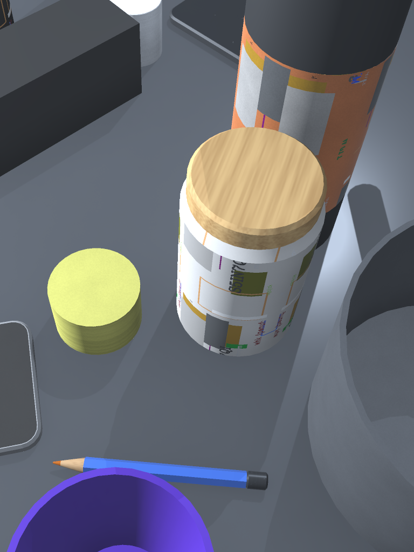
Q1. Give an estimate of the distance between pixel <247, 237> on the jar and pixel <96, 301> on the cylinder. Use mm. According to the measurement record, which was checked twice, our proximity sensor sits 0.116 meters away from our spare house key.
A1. Somewhere around 113 mm.

